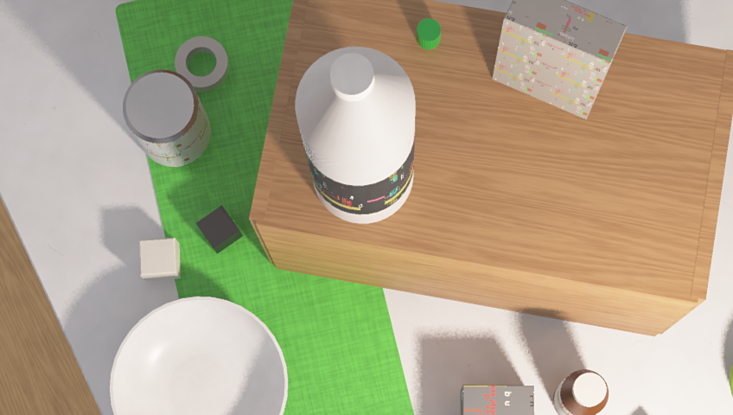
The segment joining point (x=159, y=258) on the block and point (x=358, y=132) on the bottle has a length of 511 mm.
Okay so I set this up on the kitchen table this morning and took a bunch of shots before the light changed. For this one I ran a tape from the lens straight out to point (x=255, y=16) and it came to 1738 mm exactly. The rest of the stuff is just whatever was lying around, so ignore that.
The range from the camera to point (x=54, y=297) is 1683 mm.
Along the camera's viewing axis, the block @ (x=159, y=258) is 1650 mm out.
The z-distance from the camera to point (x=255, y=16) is 1738 mm.
